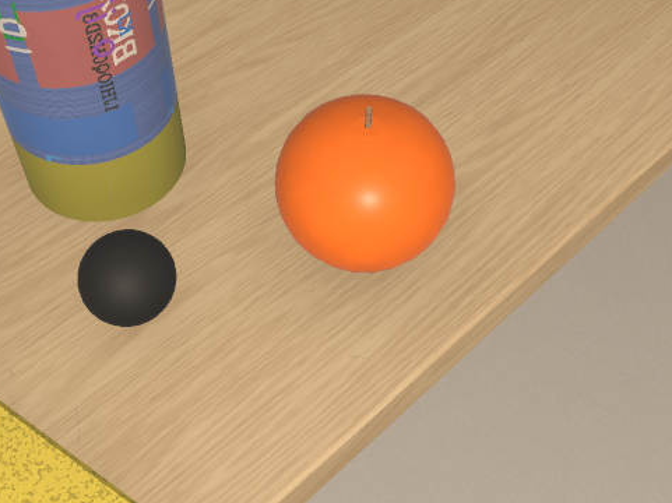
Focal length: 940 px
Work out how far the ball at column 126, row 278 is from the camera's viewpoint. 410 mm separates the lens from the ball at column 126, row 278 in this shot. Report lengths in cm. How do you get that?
Depth ≈ 41.0 cm, as given
No estimate is needed, so the answer is 41.0 cm.
